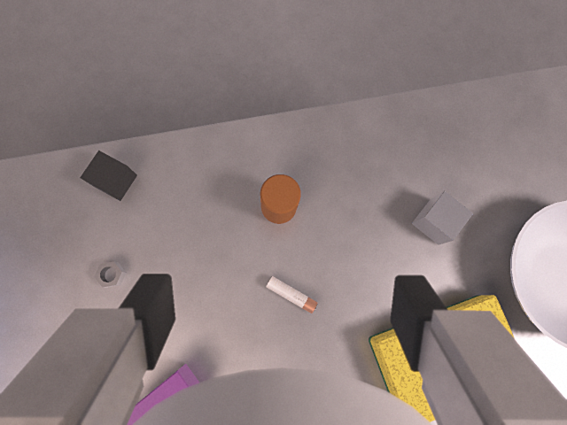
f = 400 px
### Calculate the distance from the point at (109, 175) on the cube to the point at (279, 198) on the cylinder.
141 millimetres

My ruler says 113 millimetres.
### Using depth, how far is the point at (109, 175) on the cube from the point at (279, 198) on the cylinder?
113 millimetres

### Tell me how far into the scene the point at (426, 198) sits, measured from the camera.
287 millimetres

